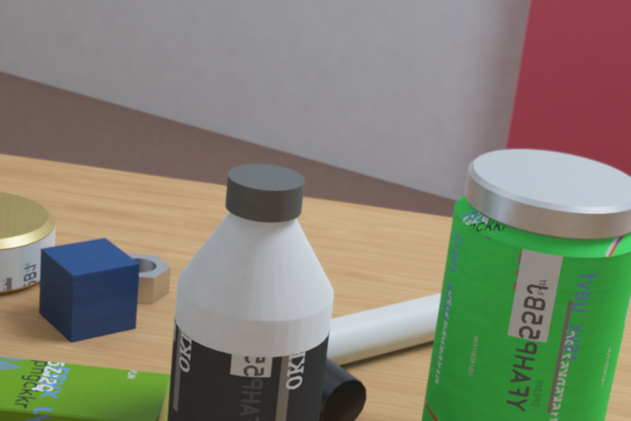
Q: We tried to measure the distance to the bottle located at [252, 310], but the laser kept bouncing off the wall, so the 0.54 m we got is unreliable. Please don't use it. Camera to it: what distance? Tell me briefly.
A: Maybe 0.469 m.
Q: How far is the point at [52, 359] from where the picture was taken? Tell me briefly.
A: Depth: 0.642 m.
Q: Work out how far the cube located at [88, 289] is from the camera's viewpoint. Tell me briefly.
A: Close to 0.656 m.
